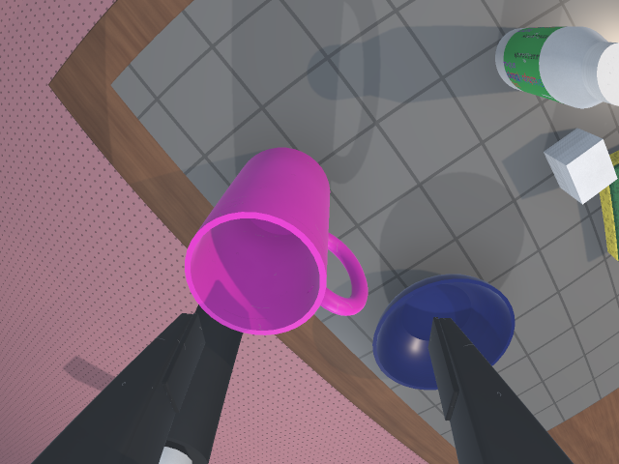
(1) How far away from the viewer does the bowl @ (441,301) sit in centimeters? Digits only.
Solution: 31.5
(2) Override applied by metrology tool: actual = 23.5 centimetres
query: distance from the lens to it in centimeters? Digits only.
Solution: 23.5
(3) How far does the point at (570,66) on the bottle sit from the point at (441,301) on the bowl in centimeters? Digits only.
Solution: 15.9
